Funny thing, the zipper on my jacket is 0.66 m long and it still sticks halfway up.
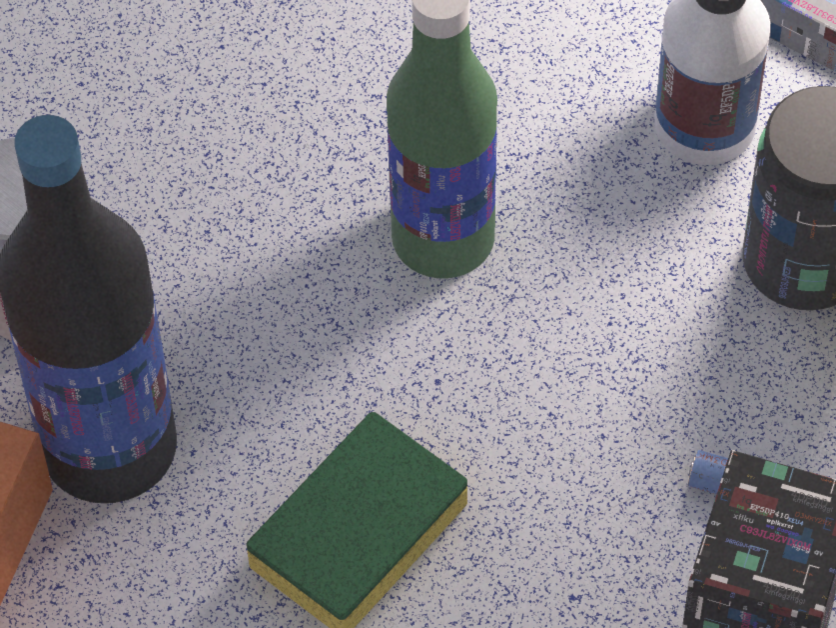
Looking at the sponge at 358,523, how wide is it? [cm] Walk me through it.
Distance ~ 170.5 cm
Endpoints: (308, 477), (407, 568)
Size in the image = sqrt((407 - 308)**2 + (568 - 477)**2) = 134 px
Focal length ~ 3150 px
Actual size = distance * size in the image / focal length = 170.5 * 134 / 3150 = 7.3 cm
